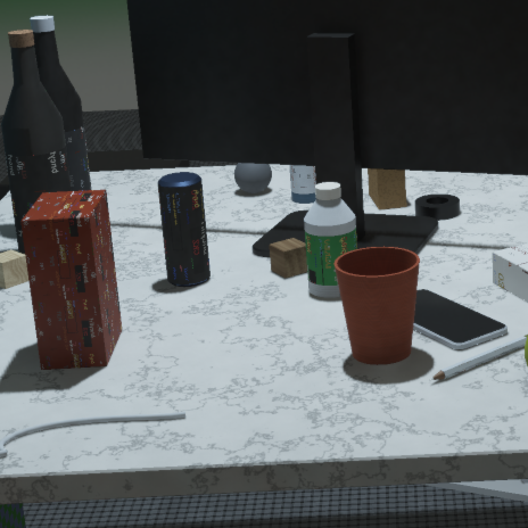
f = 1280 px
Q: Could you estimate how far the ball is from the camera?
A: 6.2 feet or so.
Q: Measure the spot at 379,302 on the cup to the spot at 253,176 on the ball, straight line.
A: Roughly 2.1 feet in a straight line.
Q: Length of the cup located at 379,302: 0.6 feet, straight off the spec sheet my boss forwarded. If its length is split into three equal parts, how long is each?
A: That comes to 0.2 feet.
